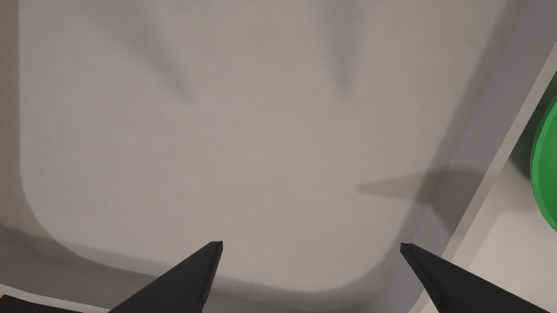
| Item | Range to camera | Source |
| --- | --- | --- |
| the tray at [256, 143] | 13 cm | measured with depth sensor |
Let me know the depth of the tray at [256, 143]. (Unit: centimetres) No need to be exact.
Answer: 13
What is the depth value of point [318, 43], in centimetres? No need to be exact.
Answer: 12
